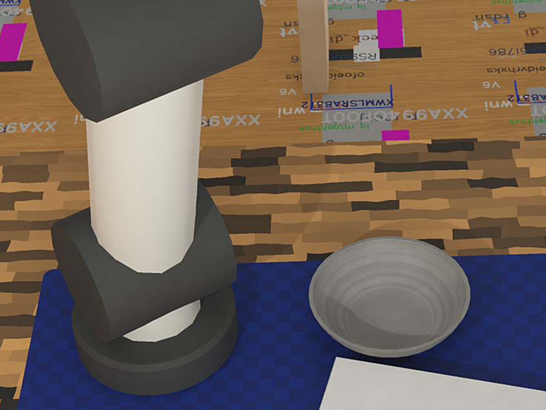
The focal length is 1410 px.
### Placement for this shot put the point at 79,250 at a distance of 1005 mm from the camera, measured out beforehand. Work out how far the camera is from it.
1005 mm

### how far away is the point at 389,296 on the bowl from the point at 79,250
approx. 269 mm

